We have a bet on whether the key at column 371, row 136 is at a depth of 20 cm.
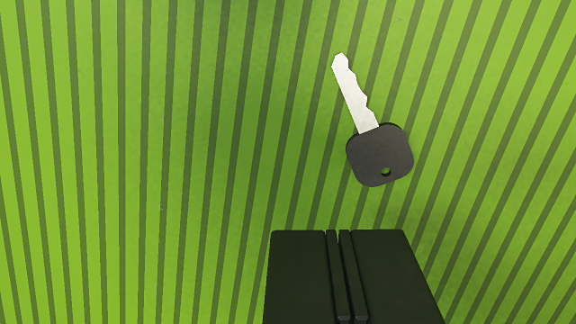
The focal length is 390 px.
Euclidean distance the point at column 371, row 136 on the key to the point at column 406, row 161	1.8 cm
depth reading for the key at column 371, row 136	14.9 cm
